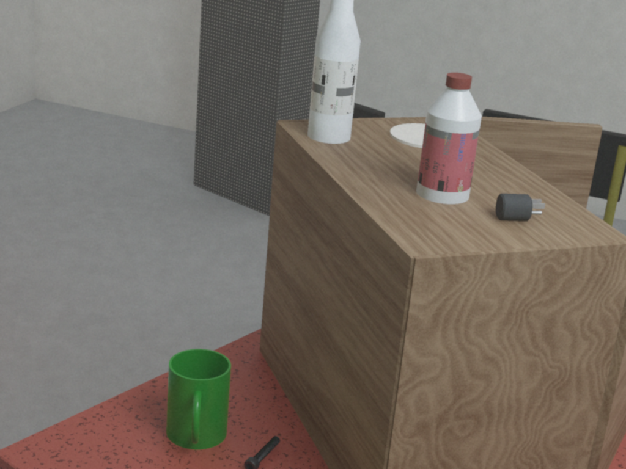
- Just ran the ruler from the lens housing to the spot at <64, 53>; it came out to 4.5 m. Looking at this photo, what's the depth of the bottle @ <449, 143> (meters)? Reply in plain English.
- 1.04 m from the camera.
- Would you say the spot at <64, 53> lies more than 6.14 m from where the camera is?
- No
